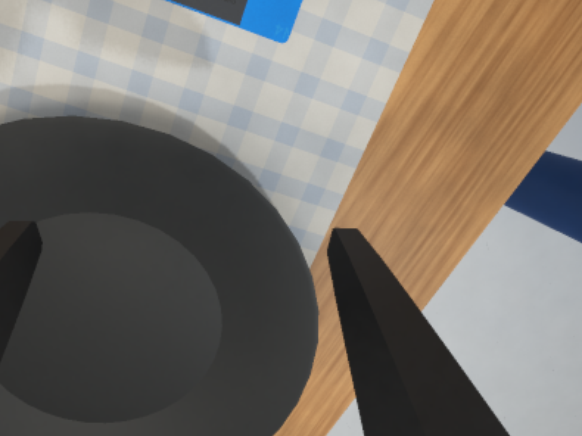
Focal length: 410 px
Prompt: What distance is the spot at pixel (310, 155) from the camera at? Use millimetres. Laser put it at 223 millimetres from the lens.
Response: 223 millimetres

